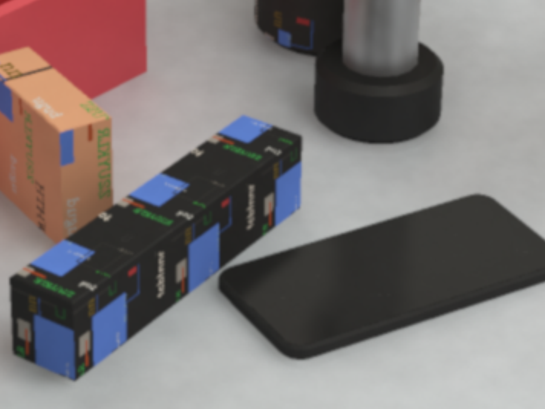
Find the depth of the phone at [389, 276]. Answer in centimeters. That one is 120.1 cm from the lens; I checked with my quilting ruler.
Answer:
The depth at the phone at [389, 276] is 120.1 cm.
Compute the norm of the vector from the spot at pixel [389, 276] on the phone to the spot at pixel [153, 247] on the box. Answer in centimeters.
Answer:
A straight line from the spot at pixel [389, 276] on the phone to the spot at pixel [153, 247] on the box would be 12.9 cm long.
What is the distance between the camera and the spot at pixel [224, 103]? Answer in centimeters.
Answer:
The depth at the spot at pixel [224, 103] is 137.2 cm.
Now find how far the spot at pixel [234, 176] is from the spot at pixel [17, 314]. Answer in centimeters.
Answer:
The distance from the spot at pixel [17, 314] to the spot at pixel [234, 176] is 14.6 cm.
